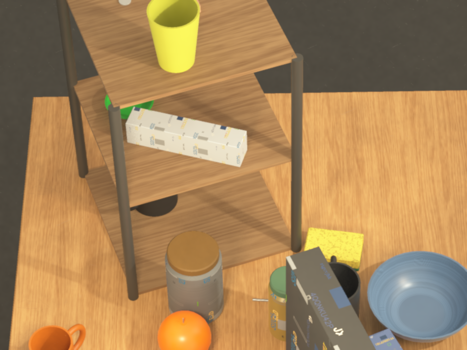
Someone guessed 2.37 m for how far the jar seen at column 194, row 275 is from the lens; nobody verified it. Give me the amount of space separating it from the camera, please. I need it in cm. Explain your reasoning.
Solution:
Physical size ≈ 13.1 cm
Endpoints: (192, 231), (195, 312)
Size in pixels = √((195 - 192)² + (312 - 231)²) = 81 px
Focal length ≈ 1860 px
Distance = focal length · physical size / size in pixels = 1860 · 13.1 / 81 = 300.8 cm
